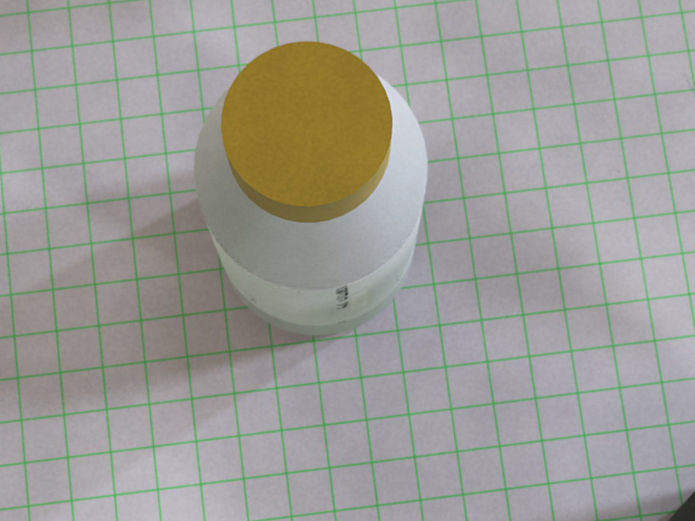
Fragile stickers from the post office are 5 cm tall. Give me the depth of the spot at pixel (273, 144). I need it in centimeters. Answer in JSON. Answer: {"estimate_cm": 29}
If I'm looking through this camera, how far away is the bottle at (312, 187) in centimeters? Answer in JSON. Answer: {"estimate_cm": 28}
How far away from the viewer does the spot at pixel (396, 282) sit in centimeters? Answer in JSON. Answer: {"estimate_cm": 36}
